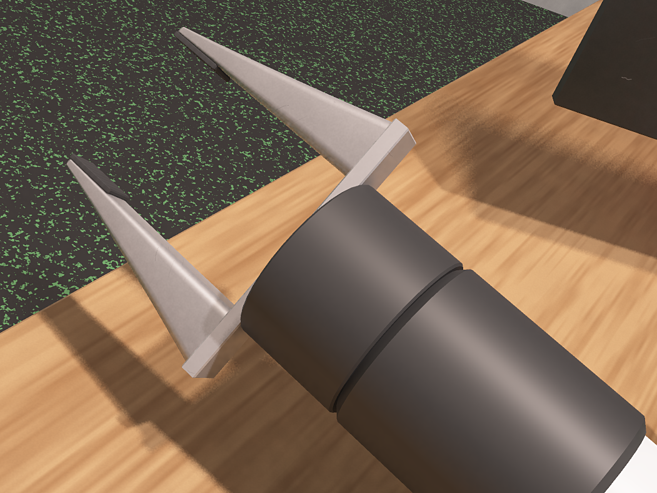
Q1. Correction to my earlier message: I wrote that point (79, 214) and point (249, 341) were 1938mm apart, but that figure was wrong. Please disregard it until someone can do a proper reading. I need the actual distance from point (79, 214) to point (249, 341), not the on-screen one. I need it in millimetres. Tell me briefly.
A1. The direct distance between point (79, 214) and point (249, 341) works out to 1444mm.

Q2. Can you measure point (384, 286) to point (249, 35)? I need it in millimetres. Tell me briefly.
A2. A straight line from point (384, 286) to point (249, 35) would be 2393mm long.

